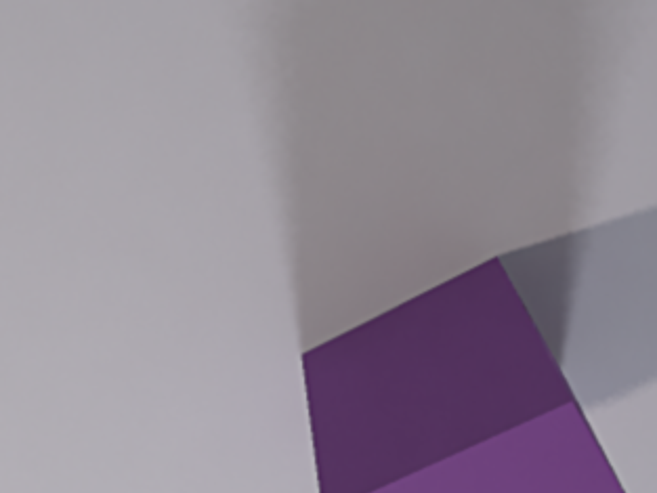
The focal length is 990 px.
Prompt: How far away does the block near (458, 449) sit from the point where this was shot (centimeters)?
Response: 21.3

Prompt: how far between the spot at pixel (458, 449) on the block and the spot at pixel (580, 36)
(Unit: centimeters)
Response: 9.8

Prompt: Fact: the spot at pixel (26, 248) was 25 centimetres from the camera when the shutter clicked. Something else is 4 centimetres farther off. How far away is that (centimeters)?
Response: 29

